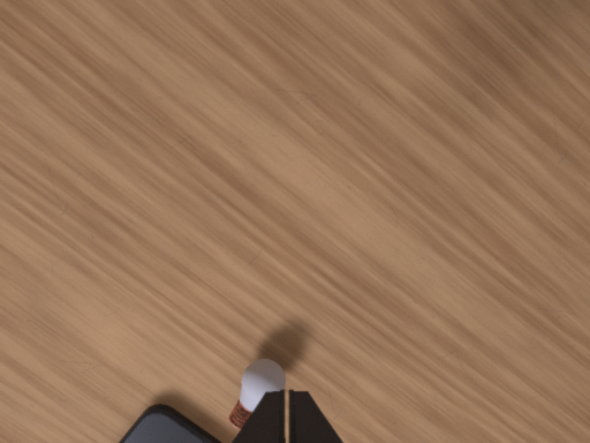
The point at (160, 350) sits 25 centimeters from the camera.
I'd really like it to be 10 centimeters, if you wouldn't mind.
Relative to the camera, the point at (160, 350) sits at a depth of 25 centimeters.
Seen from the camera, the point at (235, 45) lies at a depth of 23 centimeters.
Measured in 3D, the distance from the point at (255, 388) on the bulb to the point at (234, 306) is 4 centimeters.
